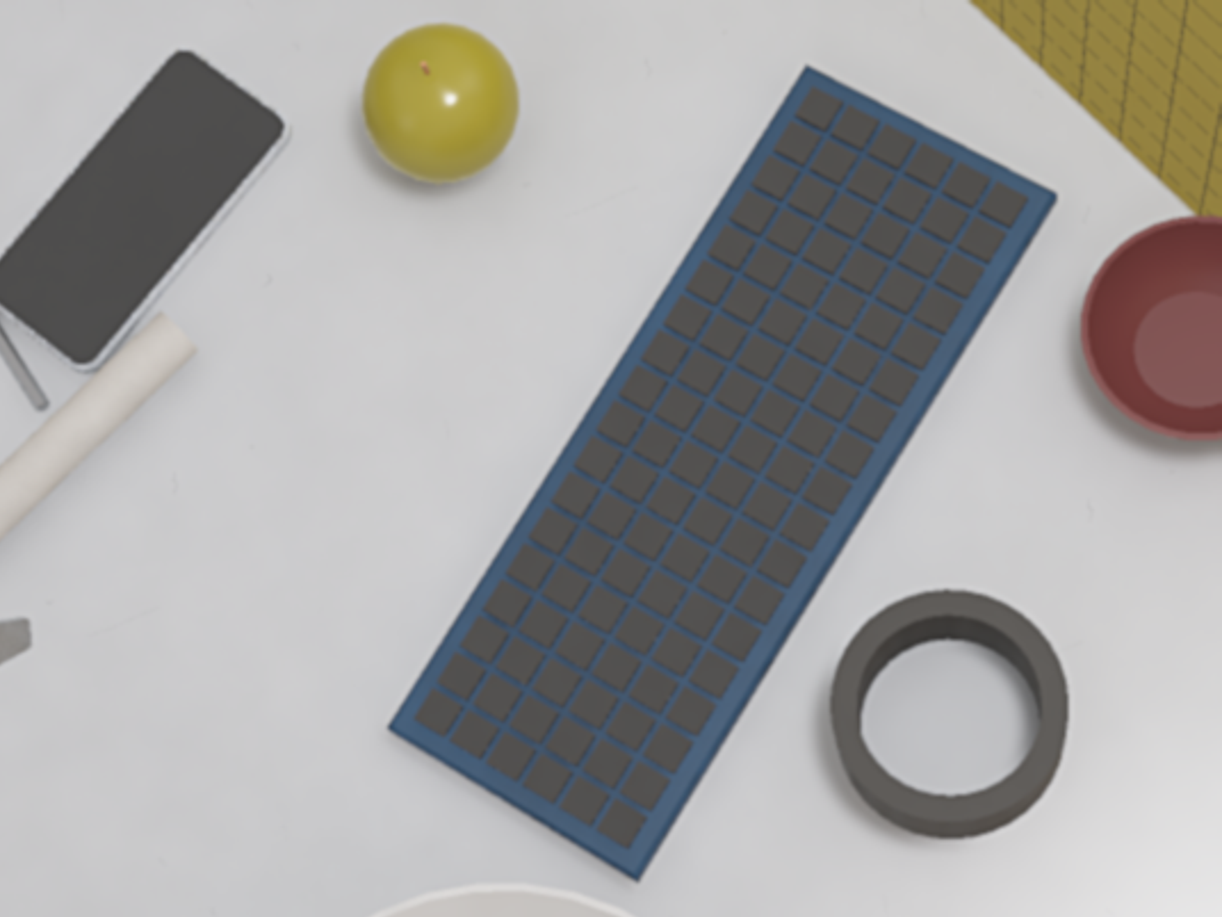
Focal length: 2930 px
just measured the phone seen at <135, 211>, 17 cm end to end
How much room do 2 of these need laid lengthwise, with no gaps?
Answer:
34 cm
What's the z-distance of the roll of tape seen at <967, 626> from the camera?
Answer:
Roughly 136 cm
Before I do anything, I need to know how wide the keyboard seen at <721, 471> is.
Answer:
Roughly 14 cm
